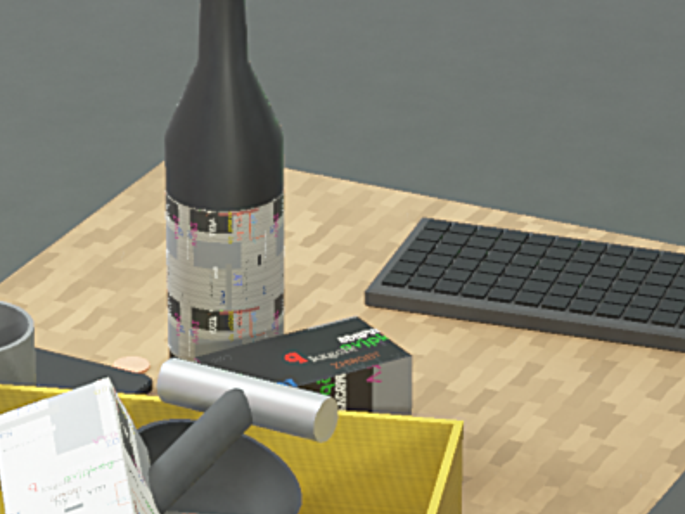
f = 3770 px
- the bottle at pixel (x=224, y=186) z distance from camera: 2.36 m.
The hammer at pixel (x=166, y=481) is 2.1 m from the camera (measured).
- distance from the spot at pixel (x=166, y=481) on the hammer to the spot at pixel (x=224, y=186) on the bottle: 0.29 m.
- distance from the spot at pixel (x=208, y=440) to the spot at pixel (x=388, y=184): 2.79 m.
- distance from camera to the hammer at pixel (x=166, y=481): 2.1 m.
